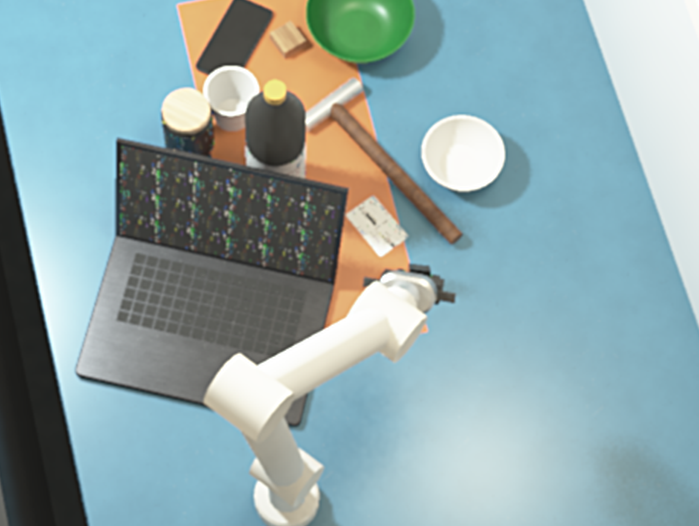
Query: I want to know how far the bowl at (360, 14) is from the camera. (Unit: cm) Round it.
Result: 306cm
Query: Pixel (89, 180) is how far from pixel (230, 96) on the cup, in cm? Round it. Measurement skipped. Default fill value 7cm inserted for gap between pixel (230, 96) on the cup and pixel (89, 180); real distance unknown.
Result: 26cm
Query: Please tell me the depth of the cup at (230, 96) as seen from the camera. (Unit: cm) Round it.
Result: 299cm
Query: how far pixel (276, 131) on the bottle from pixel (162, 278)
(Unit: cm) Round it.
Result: 32cm
